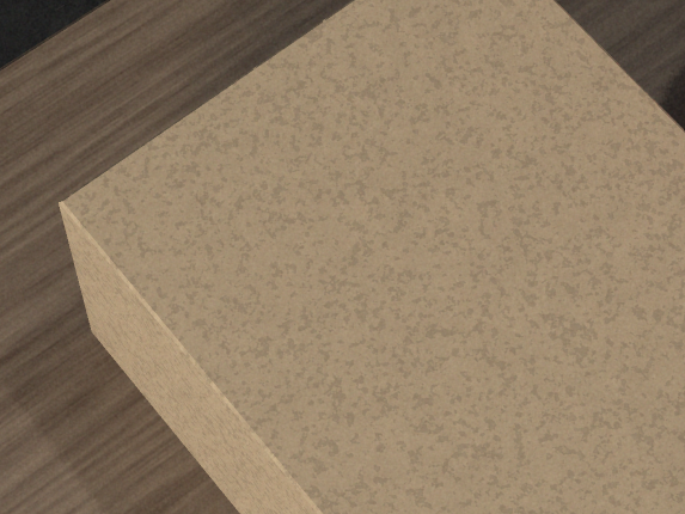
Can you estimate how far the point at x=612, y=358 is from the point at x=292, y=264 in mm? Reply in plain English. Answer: Measured in 3D, the distance from the point at x=292, y=264 to the point at x=612, y=358 is 80 millimeters.
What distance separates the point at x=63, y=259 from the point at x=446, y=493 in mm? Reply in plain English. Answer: Straight-line distance, the point at x=63, y=259 to the point at x=446, y=493: 165 millimeters.
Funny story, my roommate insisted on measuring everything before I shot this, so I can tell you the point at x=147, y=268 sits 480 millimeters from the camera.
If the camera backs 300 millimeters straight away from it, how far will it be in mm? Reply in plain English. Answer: Going by the figure you gave, it's 780 millimeters.
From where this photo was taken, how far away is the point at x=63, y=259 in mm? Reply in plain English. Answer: The distance between the lens and the point at x=63, y=259 is 572 millimeters.
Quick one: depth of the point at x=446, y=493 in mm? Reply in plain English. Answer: The point at x=446, y=493 is at a depth of 458 millimeters.
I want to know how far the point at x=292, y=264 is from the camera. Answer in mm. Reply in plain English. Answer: The distance between the lens and the point at x=292, y=264 is 481 millimeters.
